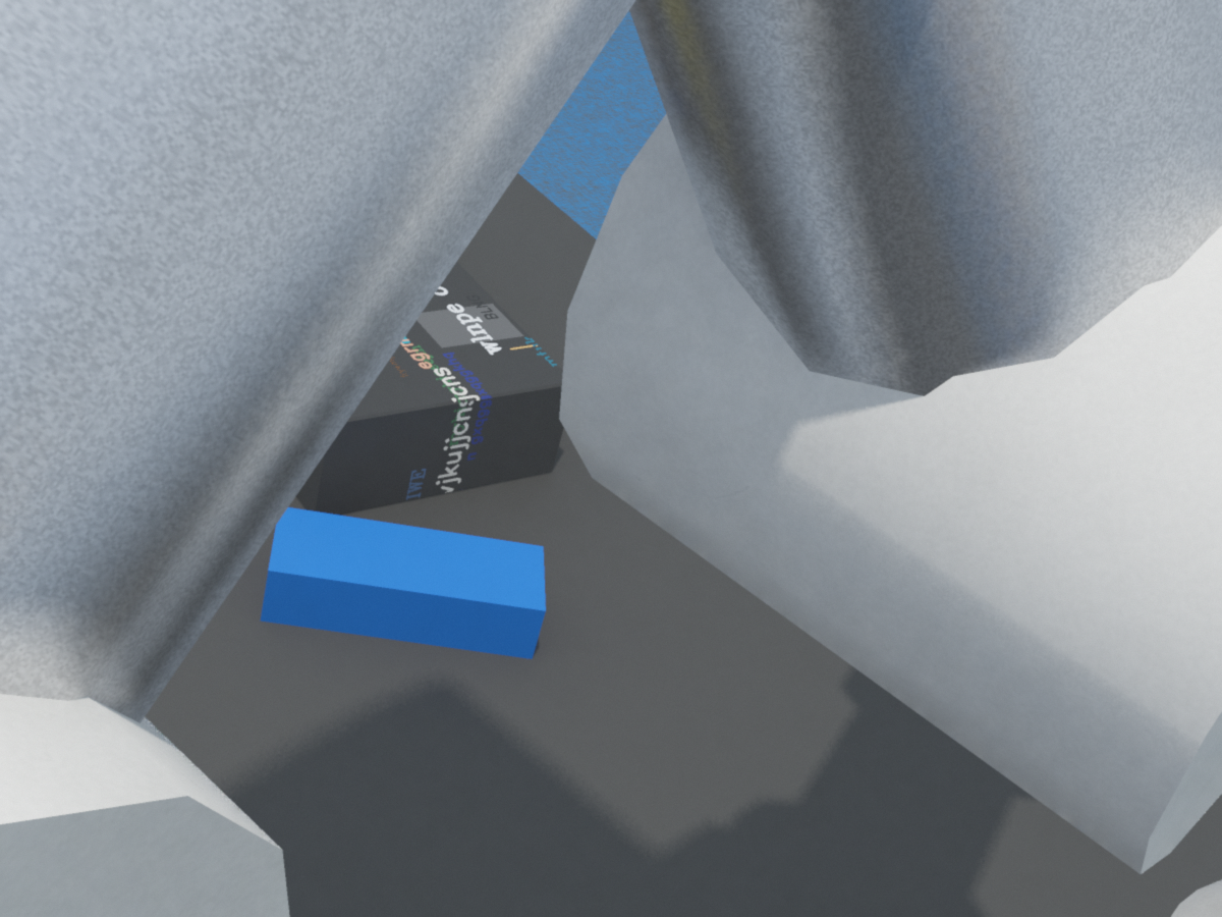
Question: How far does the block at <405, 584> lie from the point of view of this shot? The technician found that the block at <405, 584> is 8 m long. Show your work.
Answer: 8 m can't be right, so I'll go by the picture.
Real span ≈ 8.0 cm
Endpoints: (269, 563), (545, 603)
Span in the image = √((545 - 269)² + (603 - 563)²) = 279 px
Focal length ≈ 1670 px
Distance from the camera = focal length · real span / span in the image = 1670 · 8.0 / 279 = 47.9 cm
